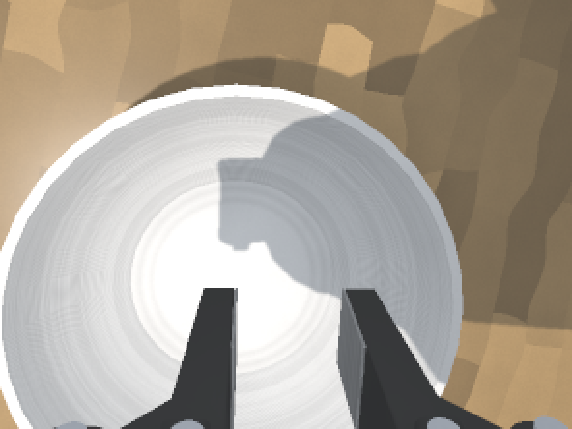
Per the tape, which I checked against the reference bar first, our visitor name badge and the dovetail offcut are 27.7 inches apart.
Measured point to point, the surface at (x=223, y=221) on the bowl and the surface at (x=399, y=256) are 2.4 inches apart.
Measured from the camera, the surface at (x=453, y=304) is 6.1 inches away.
